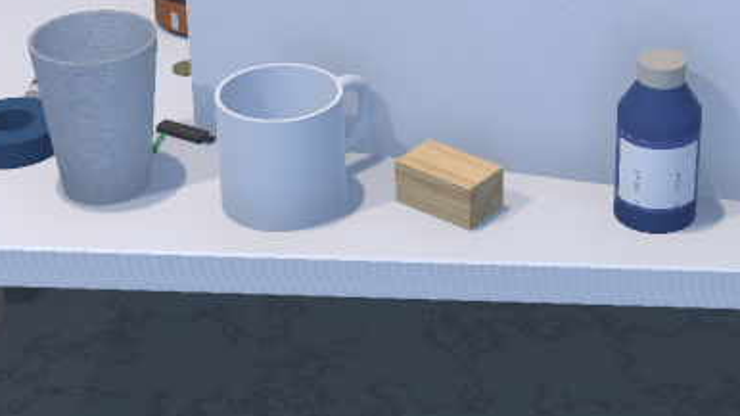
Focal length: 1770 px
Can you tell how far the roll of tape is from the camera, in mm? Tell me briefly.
1180 millimeters or so.
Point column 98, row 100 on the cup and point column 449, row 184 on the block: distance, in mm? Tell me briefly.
Straight line: 224 millimeters.
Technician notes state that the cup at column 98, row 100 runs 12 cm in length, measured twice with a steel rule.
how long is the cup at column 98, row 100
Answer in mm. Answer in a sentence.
That's given as 120 millimeters.
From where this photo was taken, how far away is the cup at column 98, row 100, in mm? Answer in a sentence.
The camera is 1048 millimeters from the cup at column 98, row 100.
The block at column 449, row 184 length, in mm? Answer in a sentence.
It's 69 millimeters long.
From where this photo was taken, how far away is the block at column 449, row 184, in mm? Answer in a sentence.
That's 1062 millimeters.
